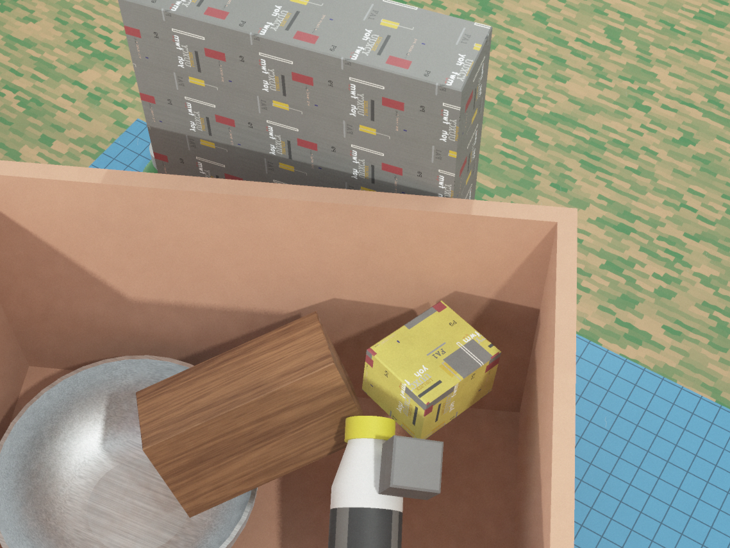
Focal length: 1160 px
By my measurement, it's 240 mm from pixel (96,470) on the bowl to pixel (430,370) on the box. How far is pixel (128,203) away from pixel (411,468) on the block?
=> 201 mm
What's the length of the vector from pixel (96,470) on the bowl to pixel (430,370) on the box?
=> 240 mm
